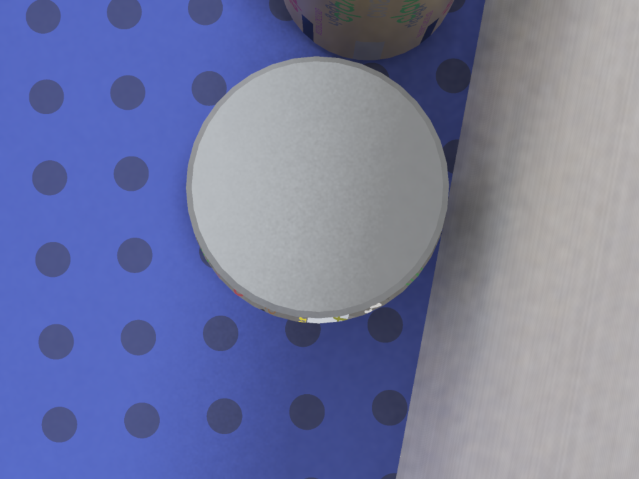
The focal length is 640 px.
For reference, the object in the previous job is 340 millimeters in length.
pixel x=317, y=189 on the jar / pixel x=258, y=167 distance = 17 millimeters
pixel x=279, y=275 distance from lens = 175 millimeters
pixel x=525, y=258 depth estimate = 154 millimeters
